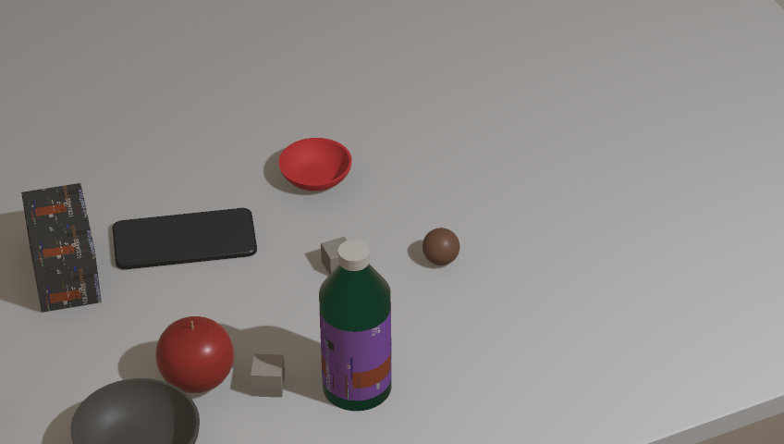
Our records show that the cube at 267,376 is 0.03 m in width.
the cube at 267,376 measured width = 0.03 m
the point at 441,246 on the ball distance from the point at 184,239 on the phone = 0.25 m
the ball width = 0.03 m
